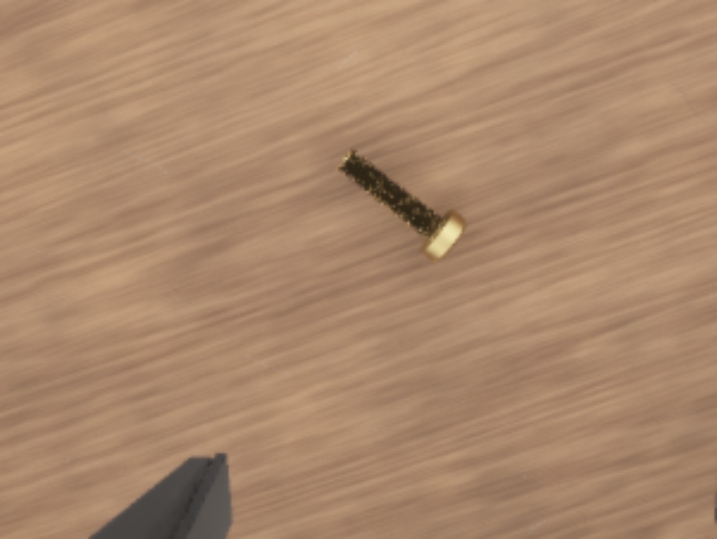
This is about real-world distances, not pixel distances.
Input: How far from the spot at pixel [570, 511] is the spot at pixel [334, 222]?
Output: My estimate is 17.9 cm.
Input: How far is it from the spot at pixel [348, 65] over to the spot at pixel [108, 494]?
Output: The distance is about 23.5 cm.
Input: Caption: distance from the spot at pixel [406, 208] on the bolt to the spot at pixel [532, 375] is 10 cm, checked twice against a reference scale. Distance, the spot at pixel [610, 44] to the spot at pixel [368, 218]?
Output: It comes to 12.5 cm.
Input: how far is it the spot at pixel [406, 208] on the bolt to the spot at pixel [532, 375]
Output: It comes to 10 cm.
